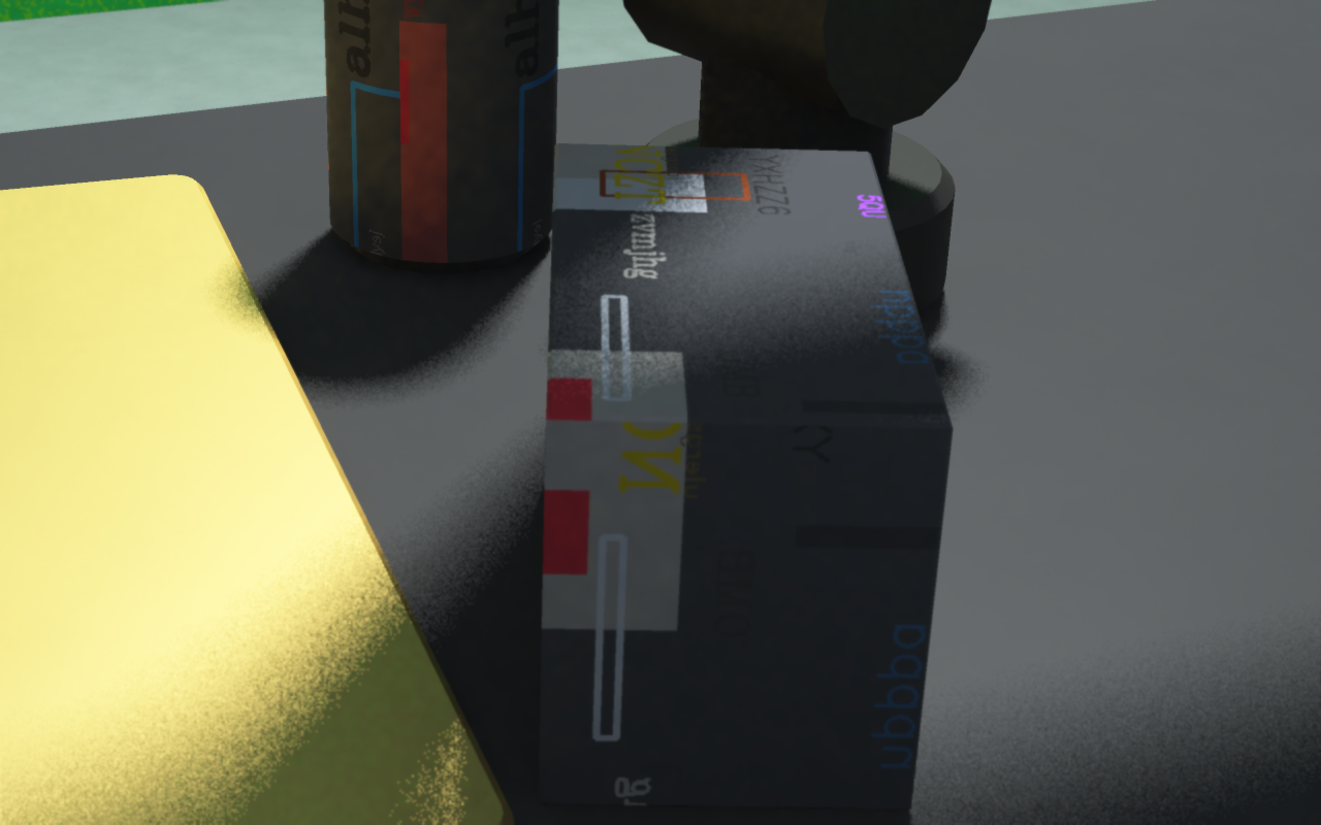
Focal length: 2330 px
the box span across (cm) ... 7
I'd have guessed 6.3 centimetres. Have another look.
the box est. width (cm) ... 7
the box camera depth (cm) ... 40.6
